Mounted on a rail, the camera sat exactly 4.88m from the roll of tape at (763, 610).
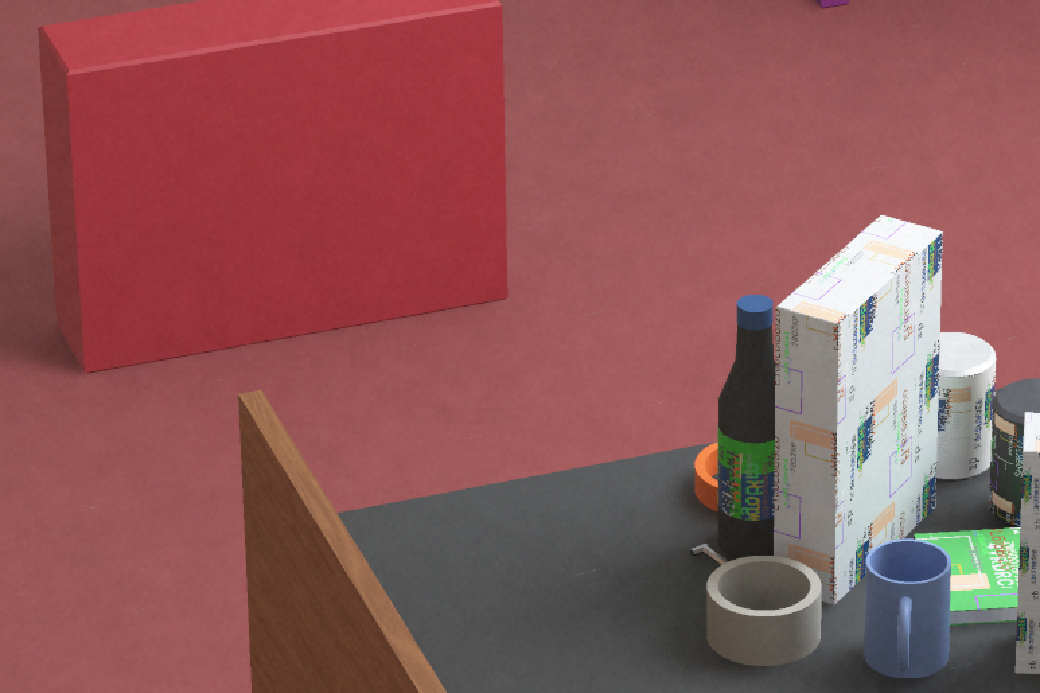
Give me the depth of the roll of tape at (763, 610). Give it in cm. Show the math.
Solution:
Depth = 488.0 cm (as stated)
There's nothing to calculate: the depth is 488.0 cm.
